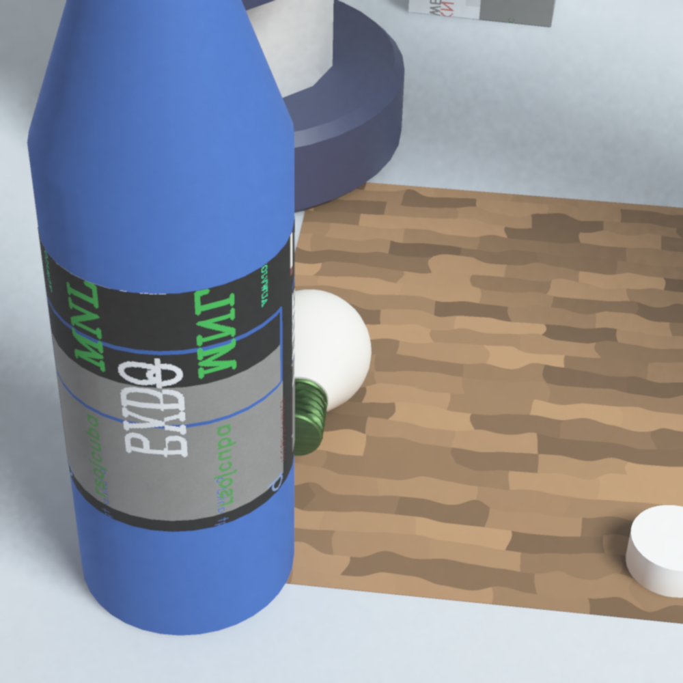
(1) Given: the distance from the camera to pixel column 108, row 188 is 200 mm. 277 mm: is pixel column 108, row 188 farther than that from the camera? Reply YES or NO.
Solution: NO
